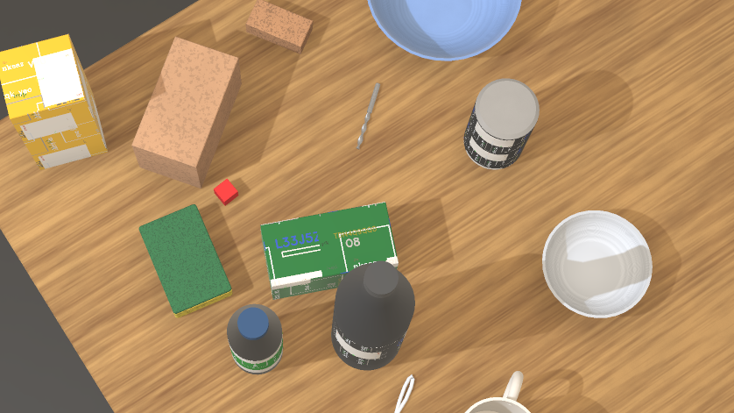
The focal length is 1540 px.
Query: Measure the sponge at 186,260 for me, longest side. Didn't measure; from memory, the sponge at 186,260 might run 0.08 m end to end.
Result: Roughly 0.11 m.
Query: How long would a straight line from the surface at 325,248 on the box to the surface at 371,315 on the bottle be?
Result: roughly 0.19 m
